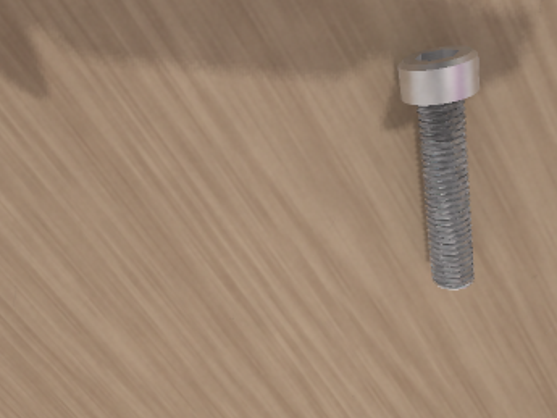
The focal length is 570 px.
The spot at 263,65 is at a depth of 212 mm.
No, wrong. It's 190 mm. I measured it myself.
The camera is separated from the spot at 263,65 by 190 mm.
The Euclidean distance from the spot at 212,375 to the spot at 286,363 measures 33 mm.
